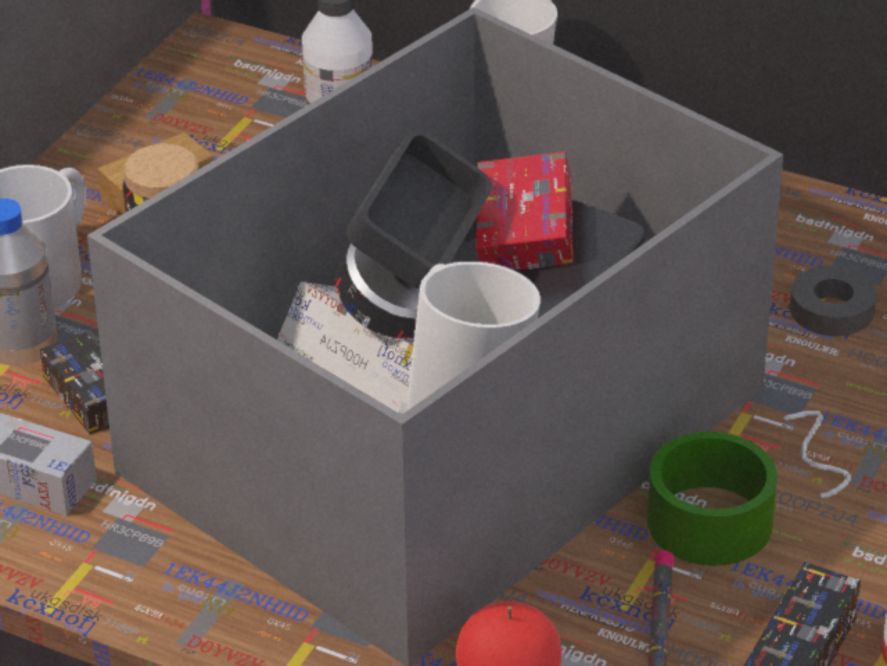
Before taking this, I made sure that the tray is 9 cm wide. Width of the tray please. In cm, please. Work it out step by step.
Physical span ≈ 9.0 cm (as stated)
No estimate is needed, so the answer is 9.0 cm.
